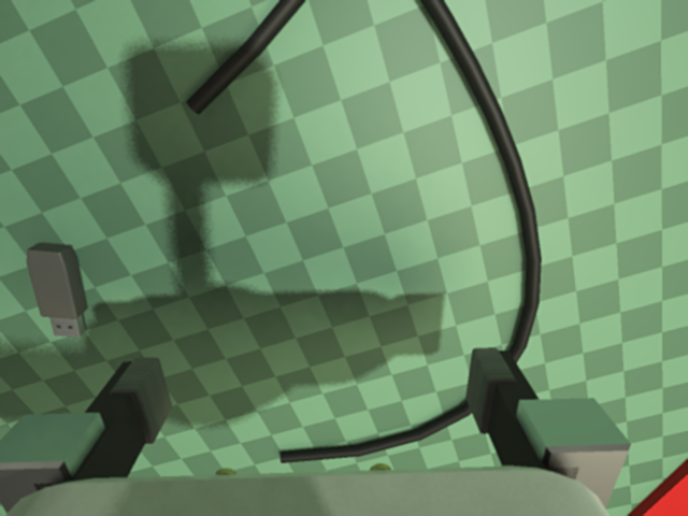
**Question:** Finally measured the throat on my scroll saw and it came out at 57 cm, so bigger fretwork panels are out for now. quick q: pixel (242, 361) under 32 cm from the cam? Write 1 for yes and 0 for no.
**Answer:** 1

